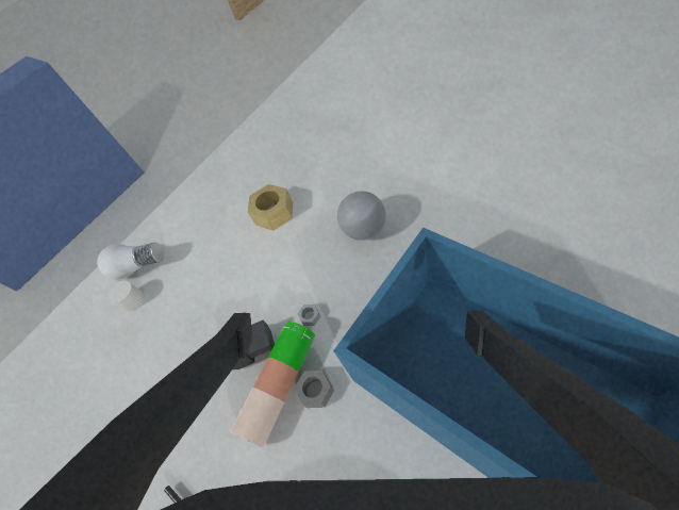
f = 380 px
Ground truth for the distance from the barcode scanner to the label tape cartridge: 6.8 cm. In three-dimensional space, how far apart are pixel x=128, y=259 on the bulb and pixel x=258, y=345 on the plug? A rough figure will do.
About 14 cm
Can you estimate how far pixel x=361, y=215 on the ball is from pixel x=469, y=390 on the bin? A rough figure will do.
About 13 cm
